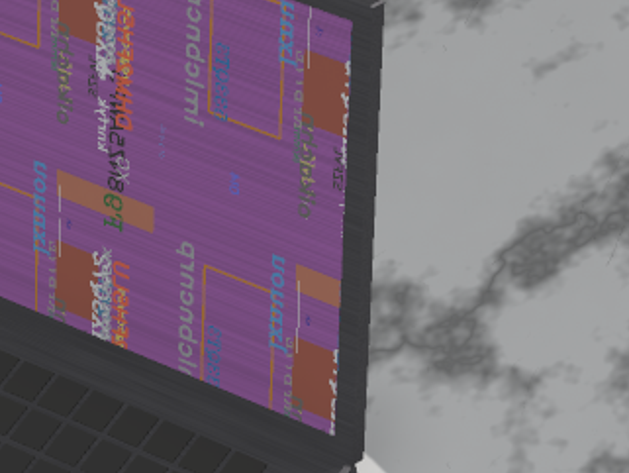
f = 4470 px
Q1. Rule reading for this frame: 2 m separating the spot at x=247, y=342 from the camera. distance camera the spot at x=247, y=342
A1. 2 m.

